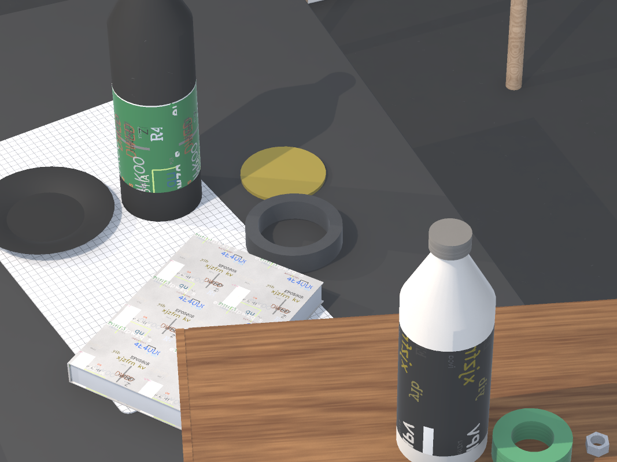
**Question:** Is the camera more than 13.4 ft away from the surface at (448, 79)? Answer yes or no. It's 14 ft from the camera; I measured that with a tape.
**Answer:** yes

